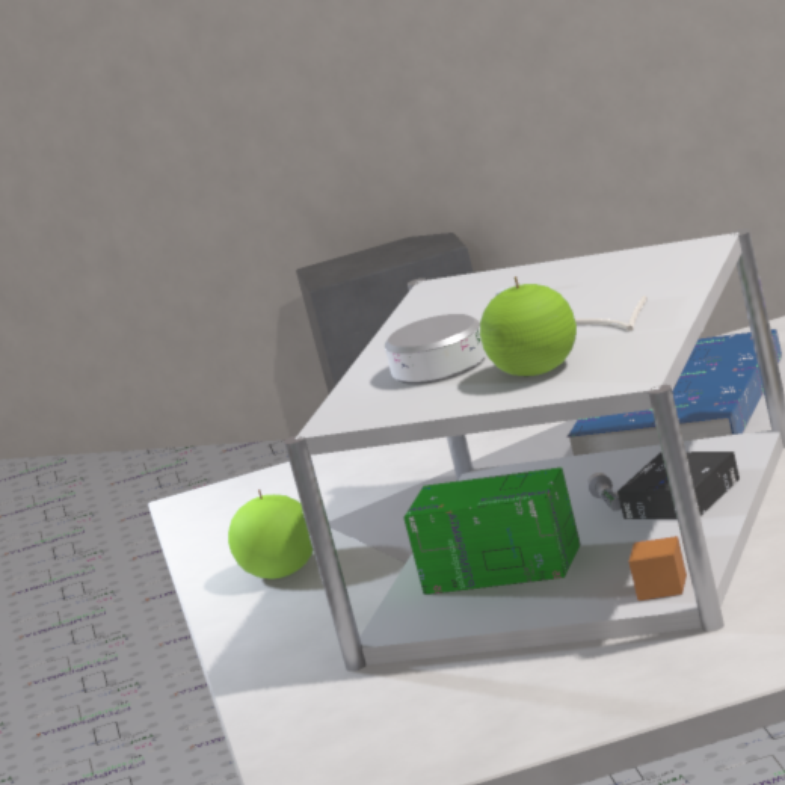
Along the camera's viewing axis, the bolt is 2.77 metres out.
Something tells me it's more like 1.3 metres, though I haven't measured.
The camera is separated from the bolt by 2.77 metres.
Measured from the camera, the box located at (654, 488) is 2.71 metres away.
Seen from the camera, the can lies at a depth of 2.57 metres.
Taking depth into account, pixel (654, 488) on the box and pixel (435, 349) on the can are 0.27 metres apart.
